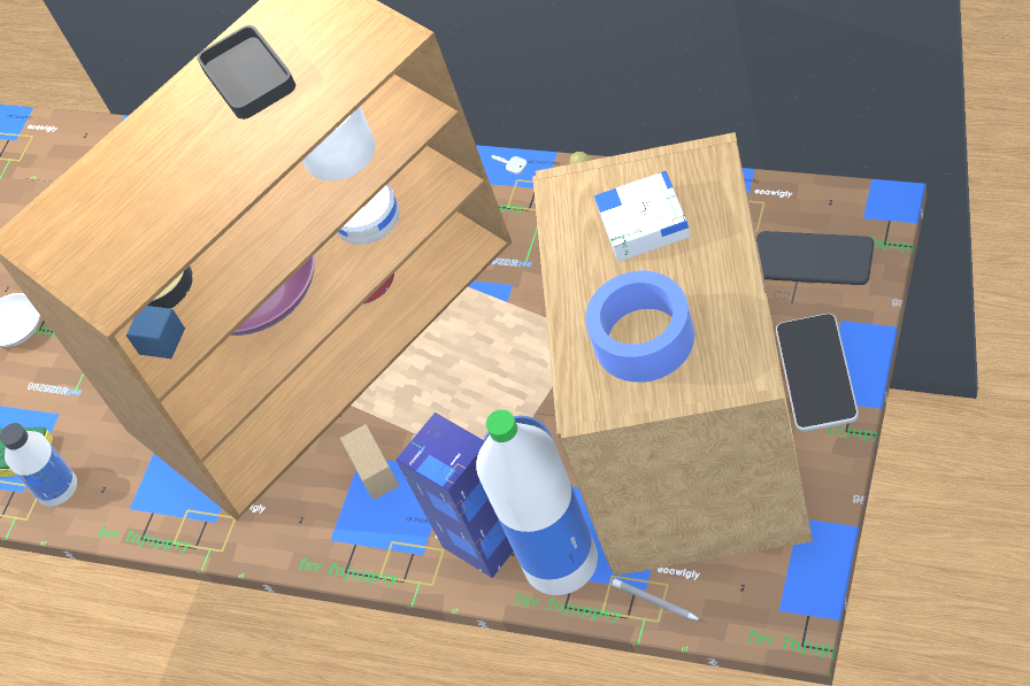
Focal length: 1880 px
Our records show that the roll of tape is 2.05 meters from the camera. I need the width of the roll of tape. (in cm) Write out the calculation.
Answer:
Distance = 205.0 cm (from the question)
Edges: (592, 342), (688, 310)
Size in the image = sqrt((688 - 592)^2 + (342 - 310)^2) = 101 px
Real size = distance * size in the image / focal length = 205.0 * 101 / 1880 = 11.0 cm
